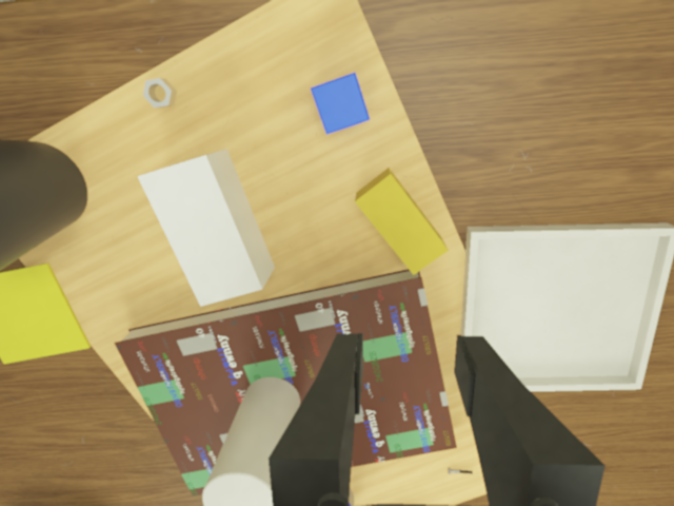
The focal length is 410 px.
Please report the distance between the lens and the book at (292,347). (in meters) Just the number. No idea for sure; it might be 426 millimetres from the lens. 0.313
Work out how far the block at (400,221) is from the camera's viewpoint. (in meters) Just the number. 0.264
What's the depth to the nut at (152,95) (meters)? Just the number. 0.275
